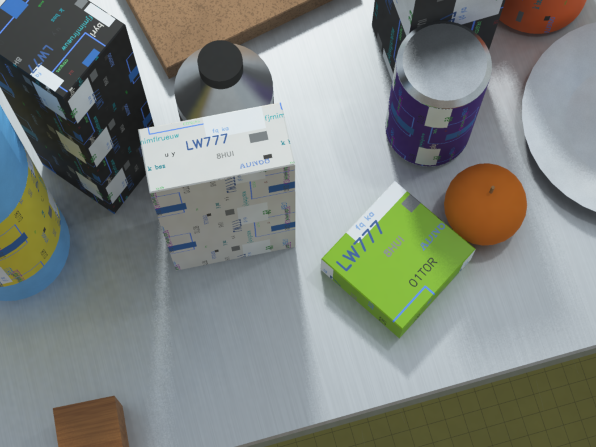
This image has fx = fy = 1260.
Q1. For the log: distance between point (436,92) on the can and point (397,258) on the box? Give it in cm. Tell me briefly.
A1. Looks like 13 cm.

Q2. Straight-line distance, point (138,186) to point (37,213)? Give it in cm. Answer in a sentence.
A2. It comes to 14 cm.

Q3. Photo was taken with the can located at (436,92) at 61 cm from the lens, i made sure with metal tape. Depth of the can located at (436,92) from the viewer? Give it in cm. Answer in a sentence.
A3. You said it's 61 cm.

